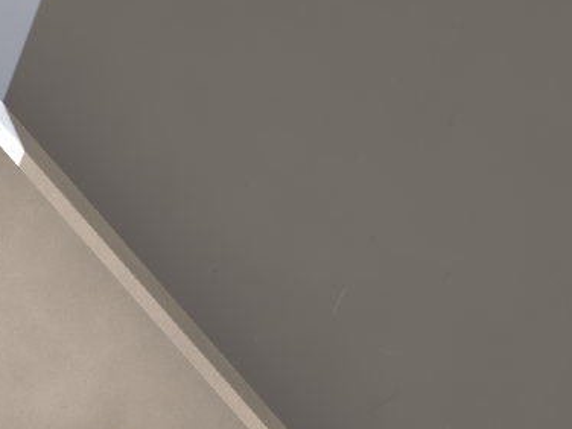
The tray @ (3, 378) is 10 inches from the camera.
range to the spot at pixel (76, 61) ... 10 inches
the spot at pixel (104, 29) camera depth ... 10 inches
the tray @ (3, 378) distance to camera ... 10 inches
